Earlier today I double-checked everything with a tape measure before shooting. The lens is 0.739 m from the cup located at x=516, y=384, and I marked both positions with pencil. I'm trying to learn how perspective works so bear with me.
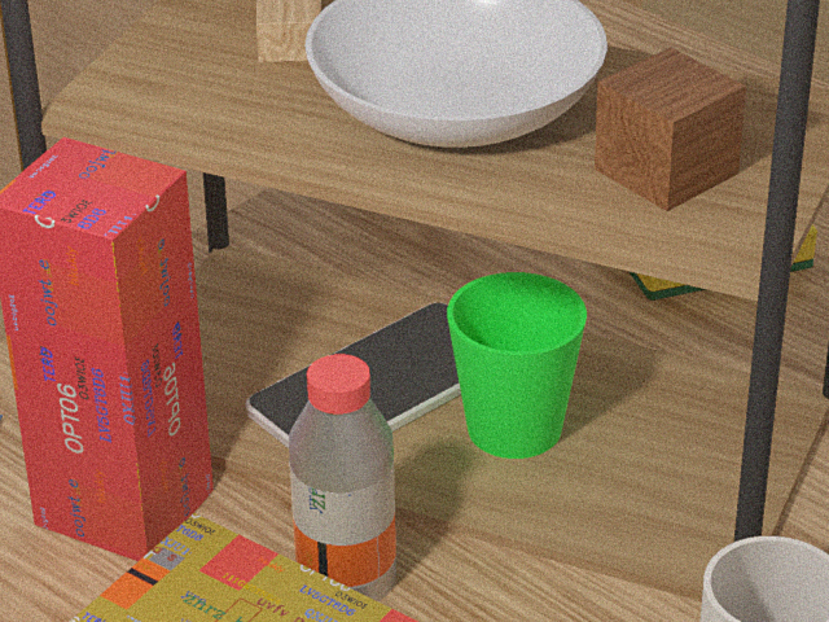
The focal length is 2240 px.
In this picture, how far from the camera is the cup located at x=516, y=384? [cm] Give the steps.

Distance from the camera ~ 73.9 cm (your figure)
There's nothing to calculate: the depth is 73.9 cm.
